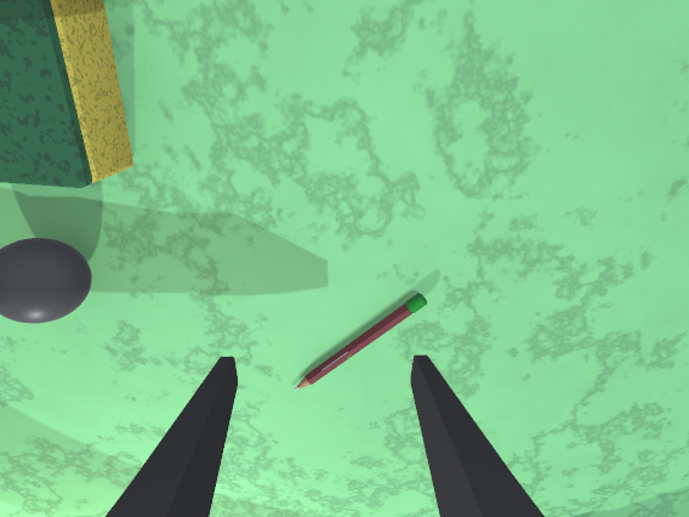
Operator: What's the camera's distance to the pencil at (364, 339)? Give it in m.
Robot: 0.21
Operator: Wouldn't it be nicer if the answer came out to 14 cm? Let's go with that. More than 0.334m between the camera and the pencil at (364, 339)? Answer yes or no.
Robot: No.
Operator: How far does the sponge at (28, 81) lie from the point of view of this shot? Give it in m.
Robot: 0.115
